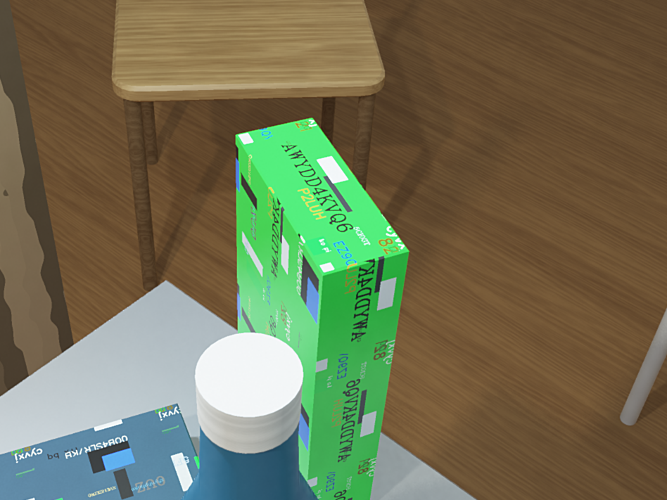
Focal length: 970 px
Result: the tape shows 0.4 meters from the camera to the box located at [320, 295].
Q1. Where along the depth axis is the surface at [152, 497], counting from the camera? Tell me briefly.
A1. The camera is 0.502 meters from the surface at [152, 497].

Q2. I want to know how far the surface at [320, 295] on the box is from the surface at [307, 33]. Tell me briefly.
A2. 1.436 meters

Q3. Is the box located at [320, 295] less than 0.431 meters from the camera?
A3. Yes.

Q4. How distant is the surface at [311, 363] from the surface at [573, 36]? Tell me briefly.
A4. I get 2.537 meters.

